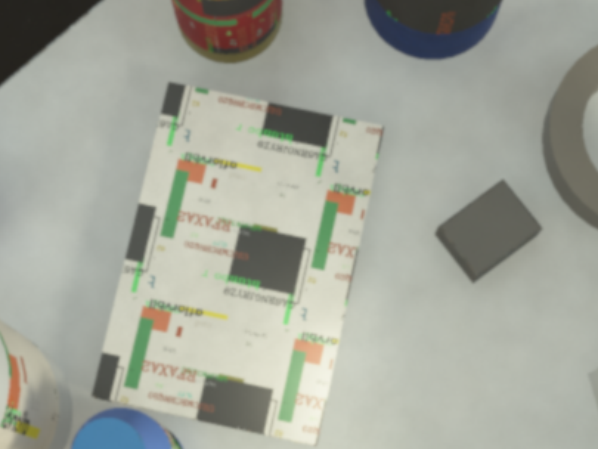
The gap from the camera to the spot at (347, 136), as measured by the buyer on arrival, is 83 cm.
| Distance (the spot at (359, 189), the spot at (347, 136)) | 3.4 cm |
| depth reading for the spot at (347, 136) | 83 cm |
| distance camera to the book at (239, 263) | 81.3 cm |
